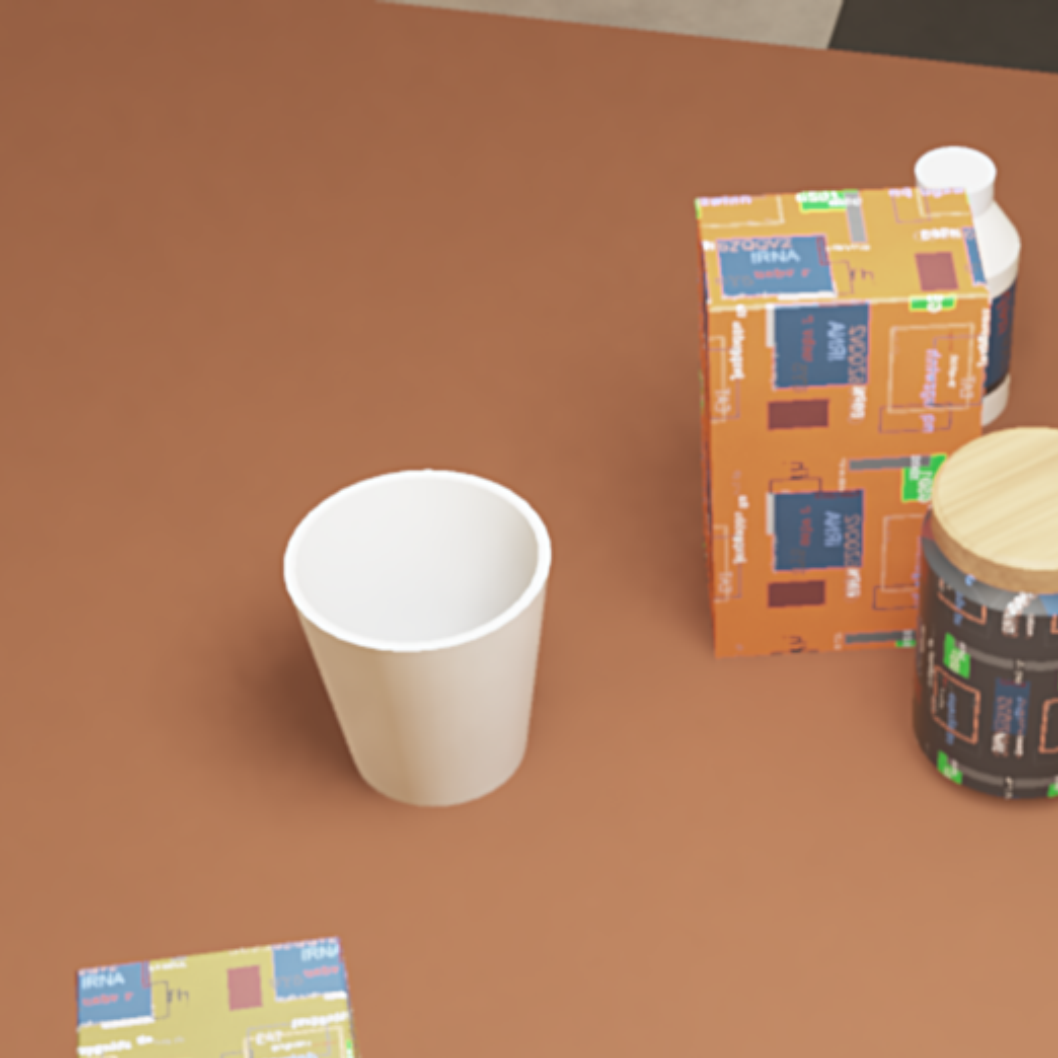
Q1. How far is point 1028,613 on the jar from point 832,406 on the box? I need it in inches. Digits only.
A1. 4.2

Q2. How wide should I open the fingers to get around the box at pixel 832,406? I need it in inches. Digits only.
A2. 3.8

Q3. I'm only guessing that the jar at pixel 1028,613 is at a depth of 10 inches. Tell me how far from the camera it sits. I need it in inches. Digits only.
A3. 39.1

